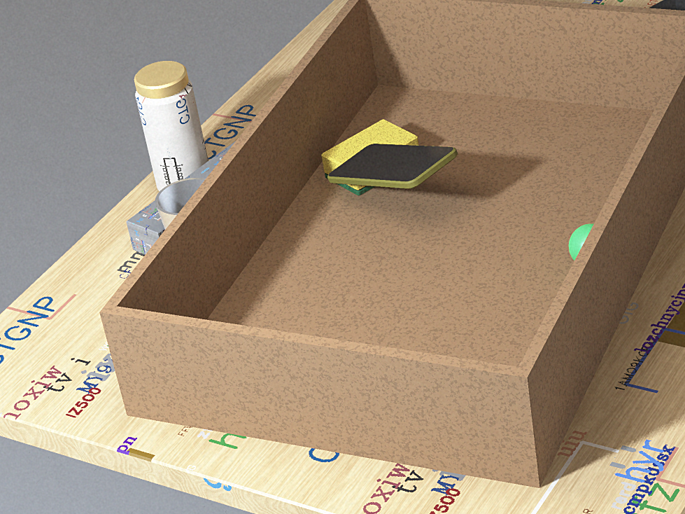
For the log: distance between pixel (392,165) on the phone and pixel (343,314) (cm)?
18 centimetres
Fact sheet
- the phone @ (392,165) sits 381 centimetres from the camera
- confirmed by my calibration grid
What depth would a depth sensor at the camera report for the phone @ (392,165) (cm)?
381 centimetres
